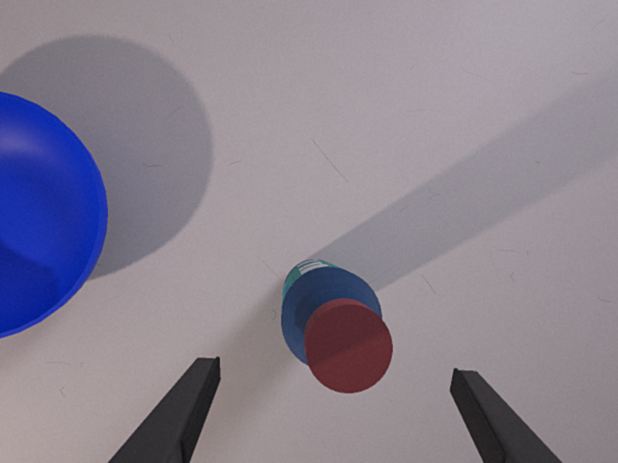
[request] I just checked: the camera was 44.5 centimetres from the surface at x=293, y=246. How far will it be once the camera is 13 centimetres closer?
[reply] 31.5 centimetres.
